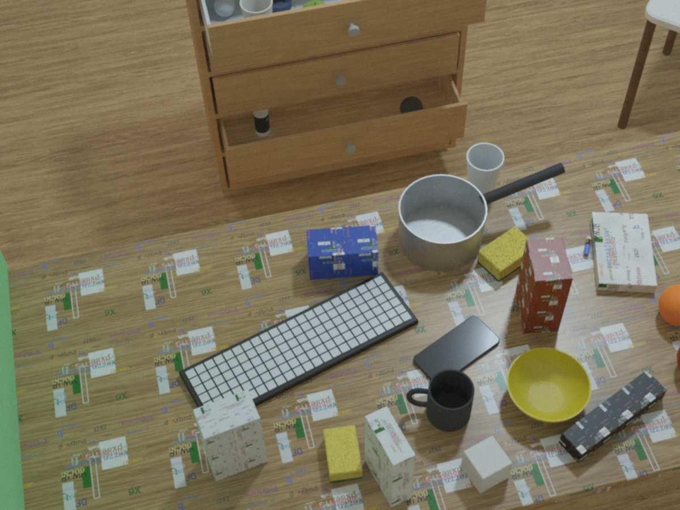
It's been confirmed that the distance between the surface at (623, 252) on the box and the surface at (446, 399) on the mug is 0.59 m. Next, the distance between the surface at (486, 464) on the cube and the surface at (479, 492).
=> 0.08 m.
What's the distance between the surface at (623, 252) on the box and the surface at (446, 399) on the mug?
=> 0.59 m.
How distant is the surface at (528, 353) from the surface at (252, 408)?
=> 0.65 m.
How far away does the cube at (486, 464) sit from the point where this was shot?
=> 2.17 m.
